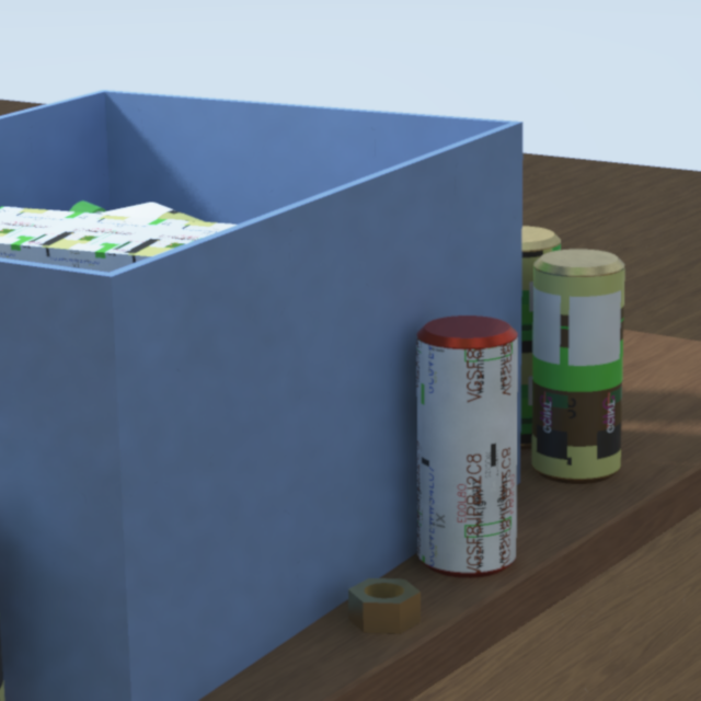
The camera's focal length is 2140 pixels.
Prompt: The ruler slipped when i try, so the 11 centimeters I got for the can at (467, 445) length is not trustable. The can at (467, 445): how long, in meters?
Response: 0.14 meters

